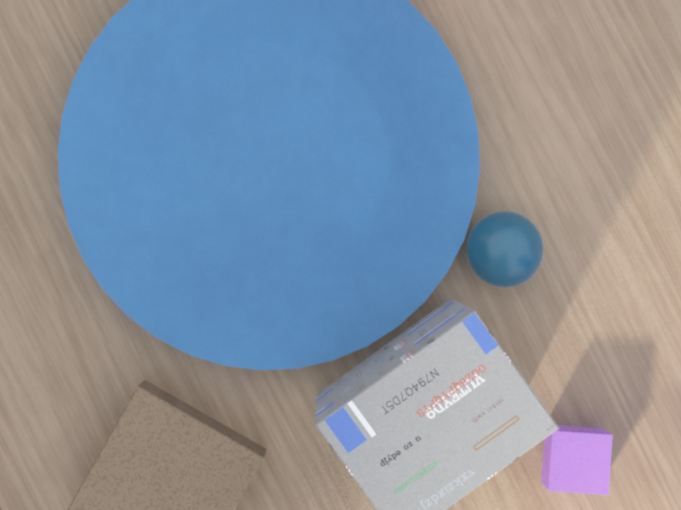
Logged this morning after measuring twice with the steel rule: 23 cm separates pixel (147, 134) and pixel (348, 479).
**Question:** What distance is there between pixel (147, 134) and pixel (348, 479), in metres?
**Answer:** 0.23

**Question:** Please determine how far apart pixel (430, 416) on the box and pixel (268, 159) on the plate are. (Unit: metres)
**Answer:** 0.223

